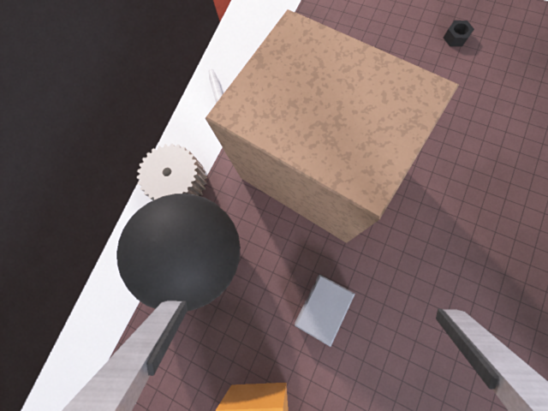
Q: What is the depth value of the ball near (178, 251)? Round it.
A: approximately 5 inches
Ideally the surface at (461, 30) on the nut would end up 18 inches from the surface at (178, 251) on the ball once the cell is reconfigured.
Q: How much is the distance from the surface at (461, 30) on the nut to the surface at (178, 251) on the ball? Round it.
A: approximately 10 inches
